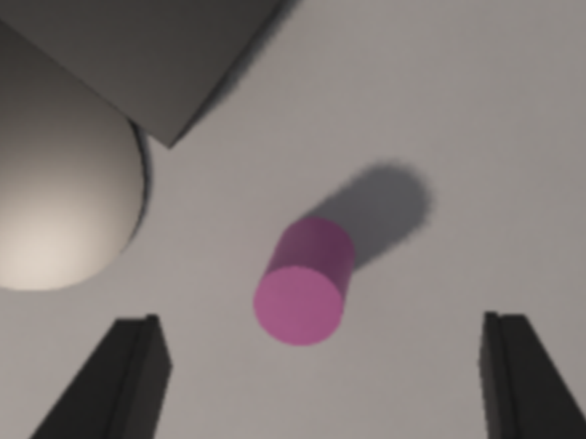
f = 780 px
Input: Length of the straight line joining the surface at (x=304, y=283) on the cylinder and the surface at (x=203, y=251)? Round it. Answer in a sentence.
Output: A string stretched from the surface at (x=304, y=283) on the cylinder to the surface at (x=203, y=251) would measure 6 cm.
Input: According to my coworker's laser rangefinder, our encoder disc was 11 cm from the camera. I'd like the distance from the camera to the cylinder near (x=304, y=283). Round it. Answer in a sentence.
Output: The depth at the cylinder near (x=304, y=283) is 26 cm.
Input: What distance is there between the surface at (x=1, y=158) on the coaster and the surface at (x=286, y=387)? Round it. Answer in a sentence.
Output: As the crow flies, the surface at (x=1, y=158) on the coaster to the surface at (x=286, y=387) is 14 cm.
